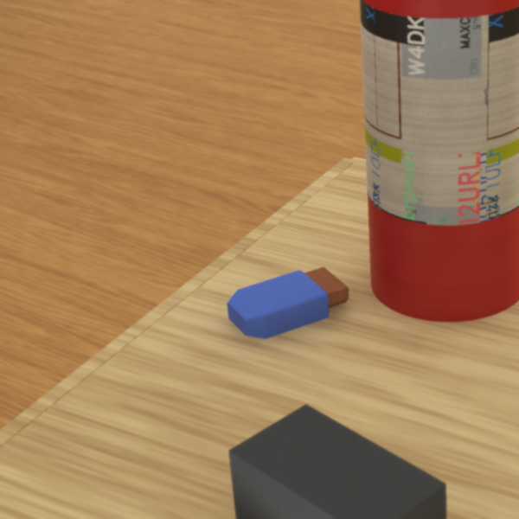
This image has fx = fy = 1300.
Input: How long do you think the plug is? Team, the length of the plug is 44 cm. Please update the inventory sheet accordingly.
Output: Roughly 44 mm. The 44 cm figure must have the wrong number or unit.
